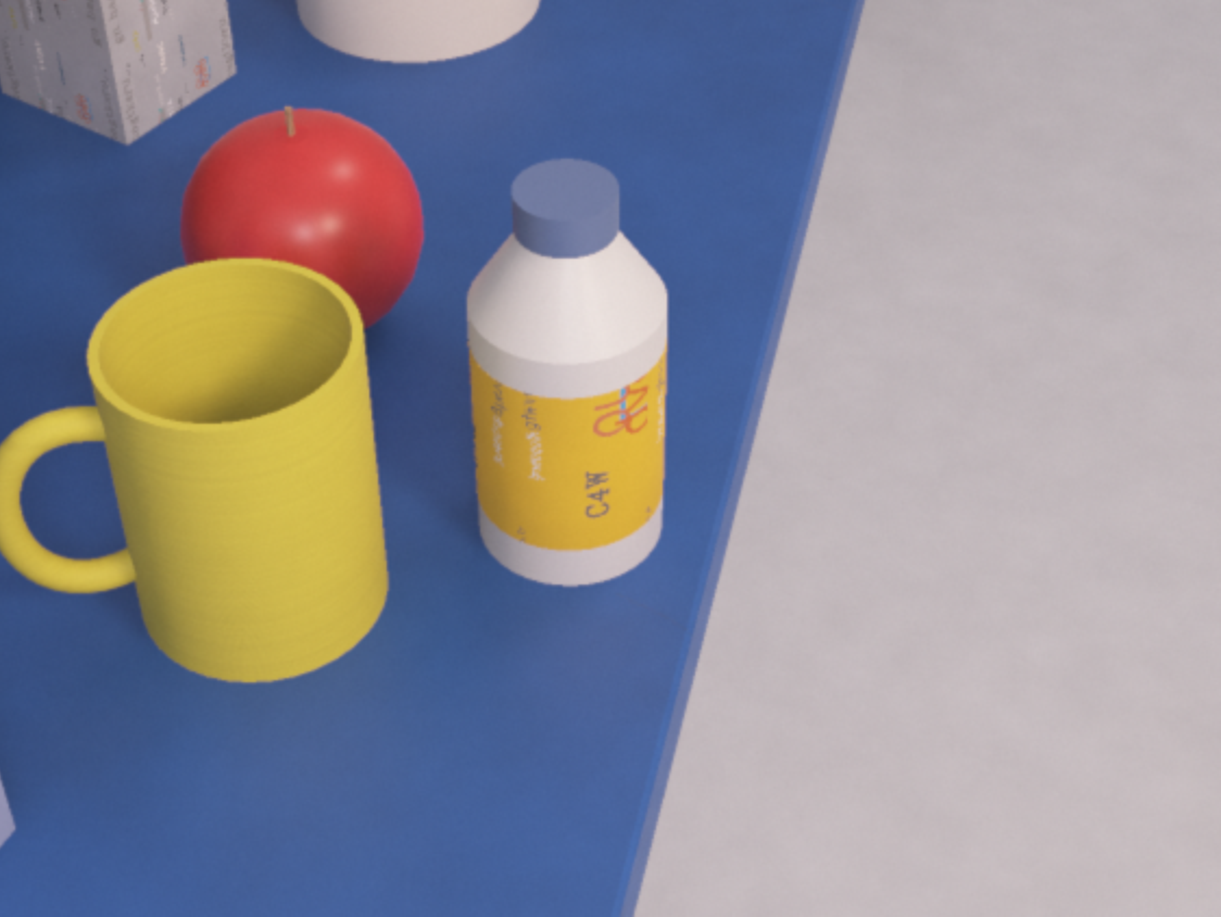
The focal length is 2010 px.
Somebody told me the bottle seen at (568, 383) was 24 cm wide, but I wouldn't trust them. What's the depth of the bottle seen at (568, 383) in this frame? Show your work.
True size ≈ 5.7 cm
Edge pixels: (470, 371), (665, 371)
Size in pixels = 665 - 470 = 195 px
Distance = focal length · true size / size in pixels = 2010 · 5.7 / 195 = 58.8 cm
